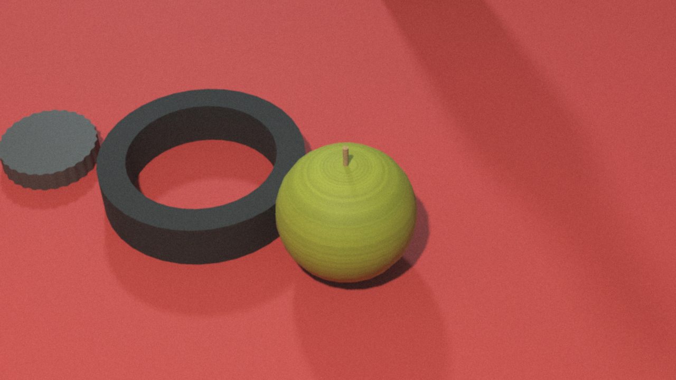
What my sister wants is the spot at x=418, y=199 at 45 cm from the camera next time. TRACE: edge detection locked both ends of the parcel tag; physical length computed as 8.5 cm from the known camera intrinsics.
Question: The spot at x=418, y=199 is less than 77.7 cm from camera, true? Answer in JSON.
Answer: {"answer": true}

